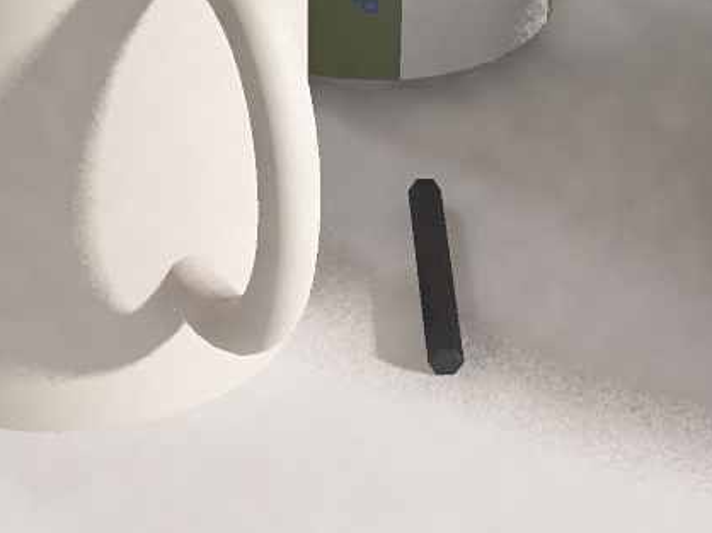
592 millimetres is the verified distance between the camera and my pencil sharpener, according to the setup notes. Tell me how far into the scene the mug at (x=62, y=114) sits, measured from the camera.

About 436 millimetres.

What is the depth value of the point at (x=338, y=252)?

About 519 millimetres.

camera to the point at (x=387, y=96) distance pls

About 567 millimetres.

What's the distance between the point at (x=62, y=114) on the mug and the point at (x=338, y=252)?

About 97 millimetres.

